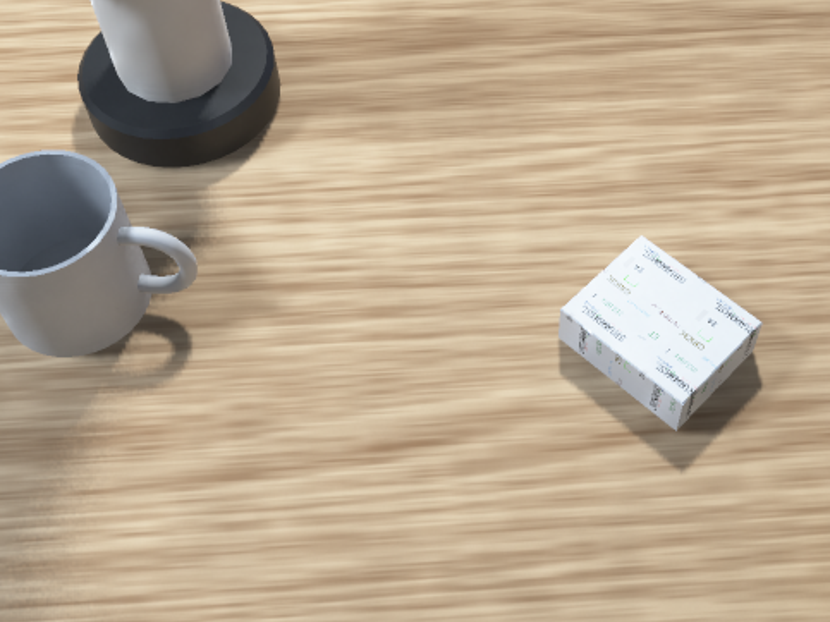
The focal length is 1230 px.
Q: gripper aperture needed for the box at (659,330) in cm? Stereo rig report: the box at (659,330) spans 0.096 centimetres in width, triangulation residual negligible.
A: That 0.096 centimetres doesn't fit this picture. I'd estimate 9 centimetres.
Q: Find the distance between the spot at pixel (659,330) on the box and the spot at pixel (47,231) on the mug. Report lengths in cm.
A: 35.8 centimetres
